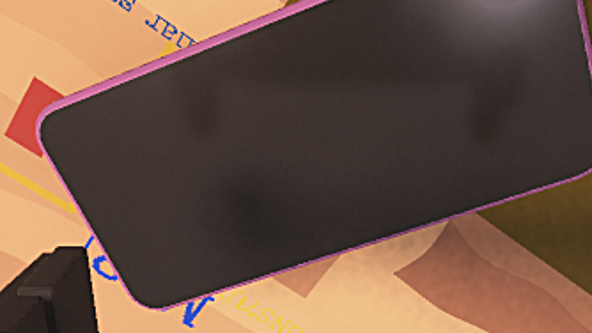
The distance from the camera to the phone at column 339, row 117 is 18.3 centimetres.
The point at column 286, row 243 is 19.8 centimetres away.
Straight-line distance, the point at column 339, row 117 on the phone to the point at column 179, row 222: 6.1 centimetres.
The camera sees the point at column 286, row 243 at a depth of 19.8 centimetres.
